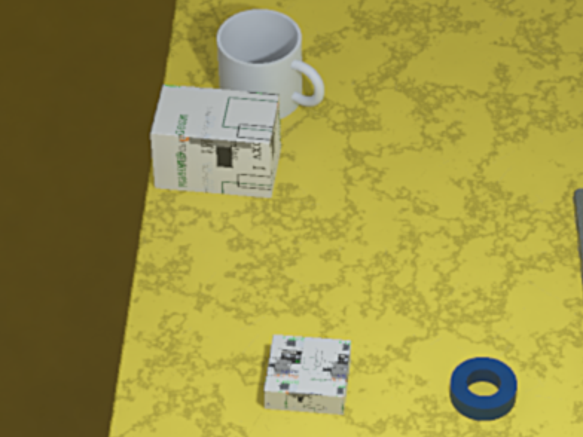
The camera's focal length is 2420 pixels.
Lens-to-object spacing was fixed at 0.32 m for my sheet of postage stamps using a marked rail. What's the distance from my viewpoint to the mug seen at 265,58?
2.56 m
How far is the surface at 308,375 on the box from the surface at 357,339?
0.09 m
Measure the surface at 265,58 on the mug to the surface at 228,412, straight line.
0.47 m
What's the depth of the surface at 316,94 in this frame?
2.48 m
